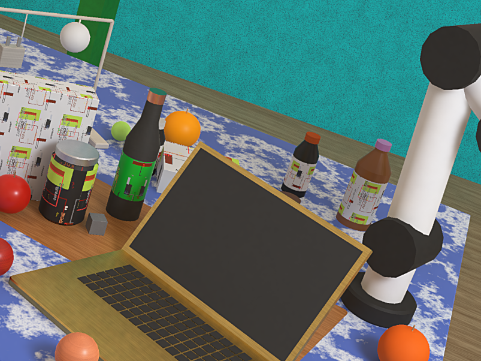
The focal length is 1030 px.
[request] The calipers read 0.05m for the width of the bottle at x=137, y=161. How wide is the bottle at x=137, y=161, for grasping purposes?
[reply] 0.05m
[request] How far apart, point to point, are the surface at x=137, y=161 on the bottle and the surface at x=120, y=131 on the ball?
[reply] 0.3m
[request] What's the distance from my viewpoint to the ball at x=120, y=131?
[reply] 1.8m
